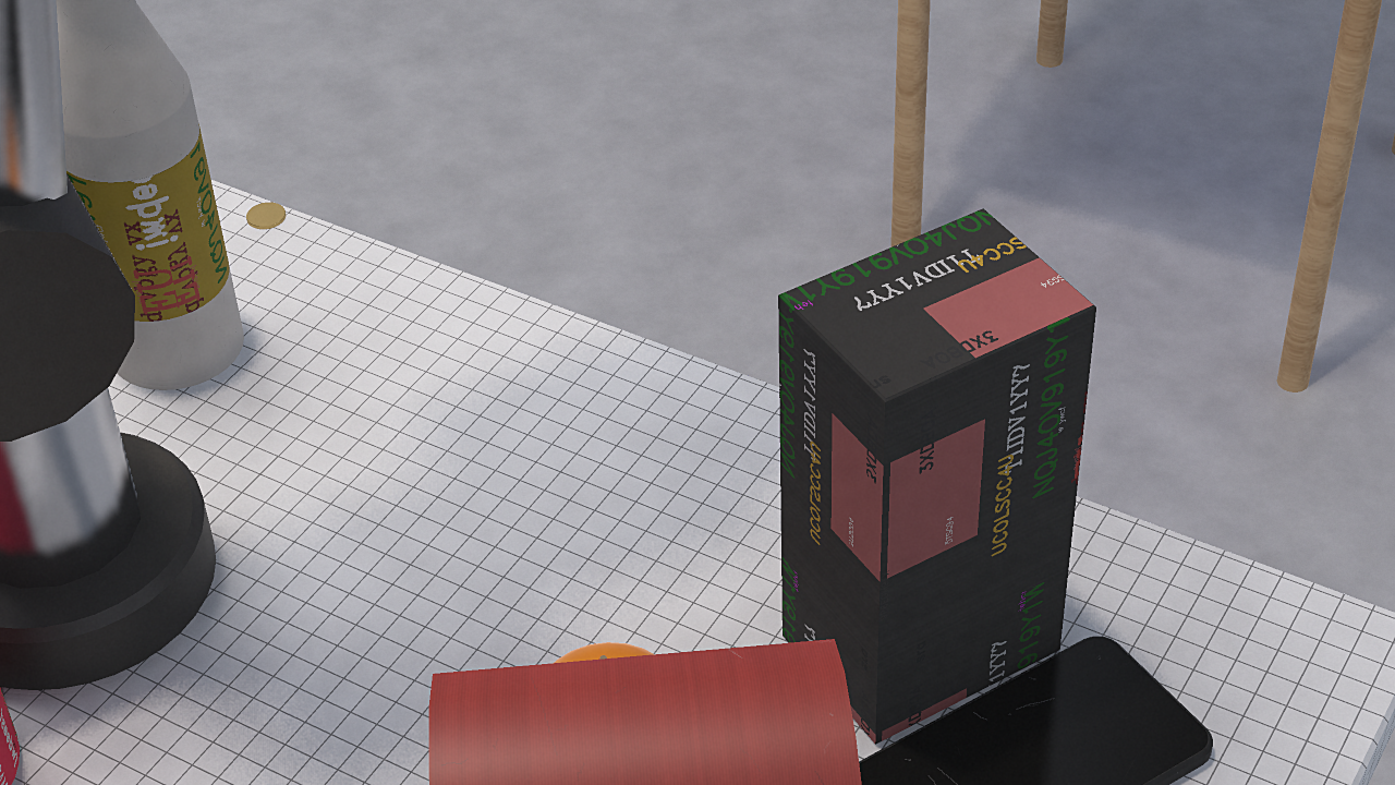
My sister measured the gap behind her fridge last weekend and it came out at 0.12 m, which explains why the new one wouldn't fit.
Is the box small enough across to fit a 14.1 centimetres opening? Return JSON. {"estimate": true}
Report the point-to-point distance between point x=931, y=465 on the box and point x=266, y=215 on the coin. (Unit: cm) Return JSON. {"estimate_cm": 44.9}
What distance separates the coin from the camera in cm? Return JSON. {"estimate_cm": 113.5}
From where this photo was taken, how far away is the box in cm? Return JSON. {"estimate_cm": 80.5}
